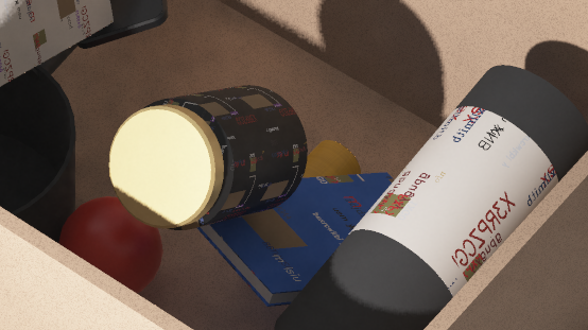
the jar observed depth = 1.88 m.
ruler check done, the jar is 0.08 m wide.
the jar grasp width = 0.08 m.
